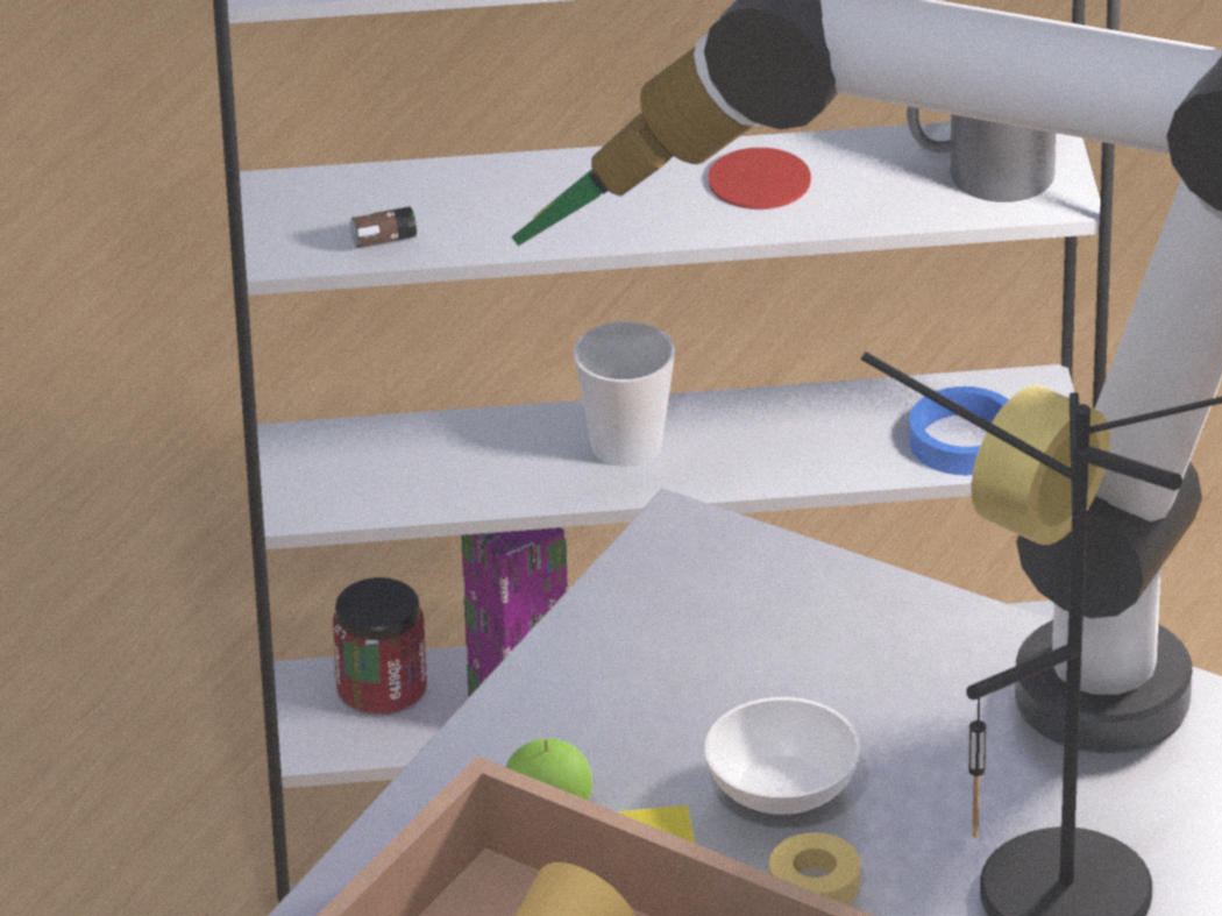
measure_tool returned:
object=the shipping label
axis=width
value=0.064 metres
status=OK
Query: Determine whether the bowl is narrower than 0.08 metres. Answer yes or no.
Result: No
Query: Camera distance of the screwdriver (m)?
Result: 4.11
